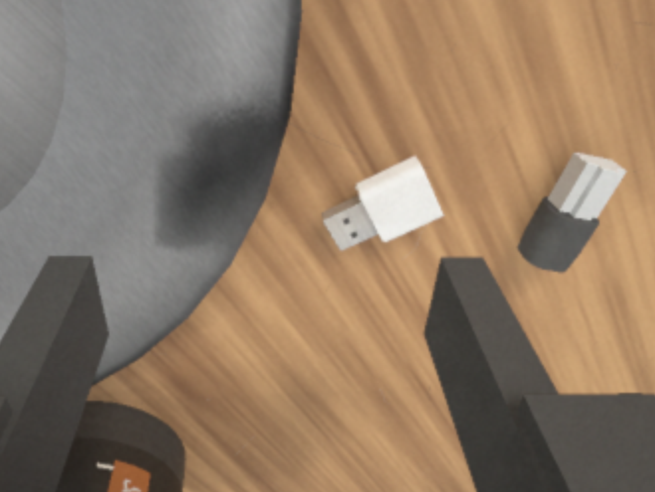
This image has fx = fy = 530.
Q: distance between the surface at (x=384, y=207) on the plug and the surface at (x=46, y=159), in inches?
3.5 inches
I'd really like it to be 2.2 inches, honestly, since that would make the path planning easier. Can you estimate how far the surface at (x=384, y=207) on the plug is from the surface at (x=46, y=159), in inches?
3.5 inches
